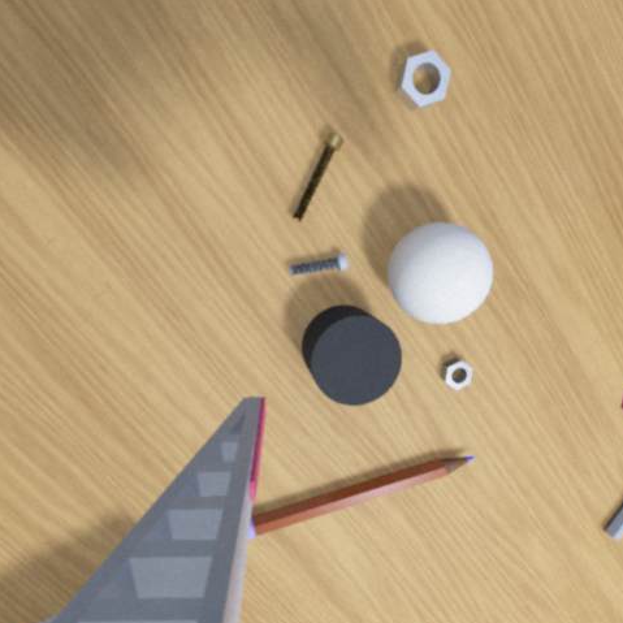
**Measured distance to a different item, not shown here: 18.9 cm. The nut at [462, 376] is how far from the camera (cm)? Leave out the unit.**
23.5

